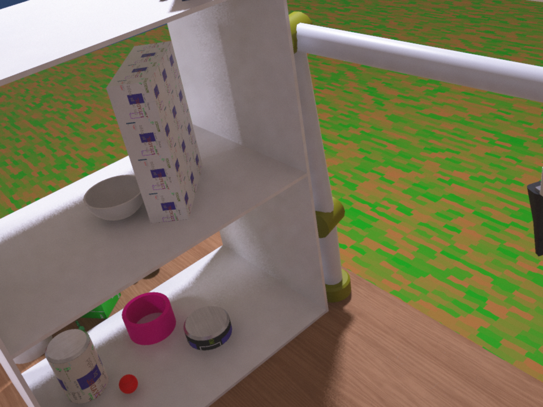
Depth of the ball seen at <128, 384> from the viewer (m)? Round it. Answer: 0.98 metres
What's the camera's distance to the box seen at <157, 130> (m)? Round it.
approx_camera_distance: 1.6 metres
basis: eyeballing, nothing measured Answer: 0.78 metres
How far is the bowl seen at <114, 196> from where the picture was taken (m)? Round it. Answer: 0.93 metres
